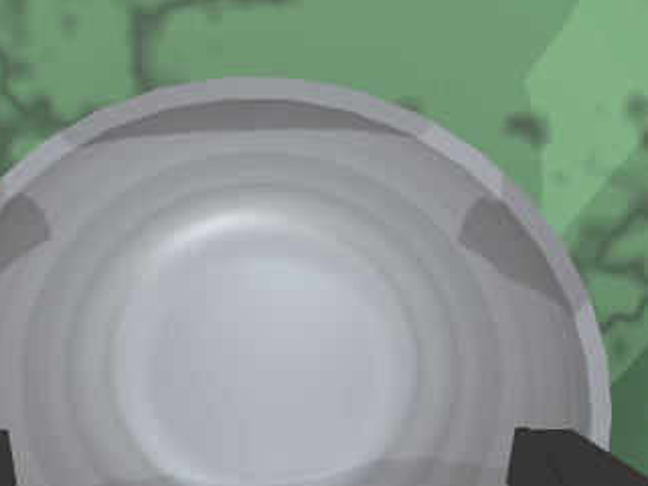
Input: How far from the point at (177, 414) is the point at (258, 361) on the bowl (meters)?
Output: Approximately 0.019 metres.
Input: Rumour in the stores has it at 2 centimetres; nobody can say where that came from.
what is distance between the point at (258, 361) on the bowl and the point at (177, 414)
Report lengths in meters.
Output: Approximately 0.019 metres.
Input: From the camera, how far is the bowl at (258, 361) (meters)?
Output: Approximately 0.133 metres.
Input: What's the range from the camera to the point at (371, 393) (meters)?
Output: Approximately 0.136 metres.
